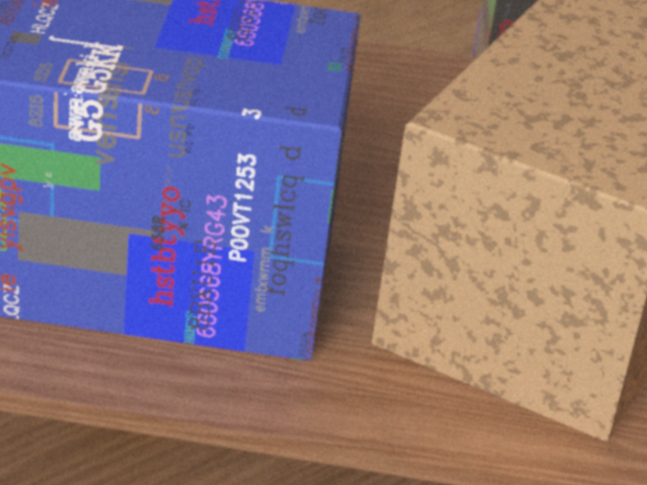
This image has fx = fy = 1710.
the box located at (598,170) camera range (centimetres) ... 43.3
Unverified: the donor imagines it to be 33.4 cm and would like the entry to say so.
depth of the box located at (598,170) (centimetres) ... 43.3
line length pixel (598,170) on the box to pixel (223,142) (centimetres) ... 9.5
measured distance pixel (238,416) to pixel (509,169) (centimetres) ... 9.7
